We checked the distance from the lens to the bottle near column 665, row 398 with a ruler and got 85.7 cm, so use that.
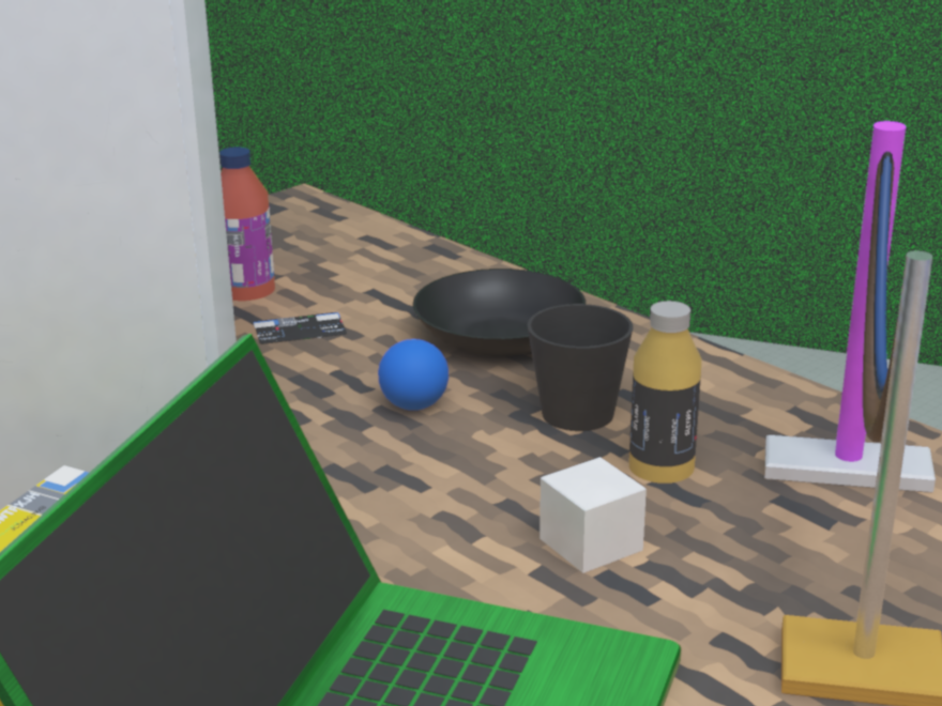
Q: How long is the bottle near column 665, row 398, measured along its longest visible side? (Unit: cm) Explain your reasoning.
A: Distance from the camera = 85.7 cm, as given
Endpoints: (660, 483), (671, 302)
Size in pixels = sqrt((671 - 660)^2 + (483 - 302)^2) = 181 px
Focal length: about 1500 px
Real size = distance from the camera * size in pixels / focal length = 85.7 * 181 / 1500 = 10.3 cm
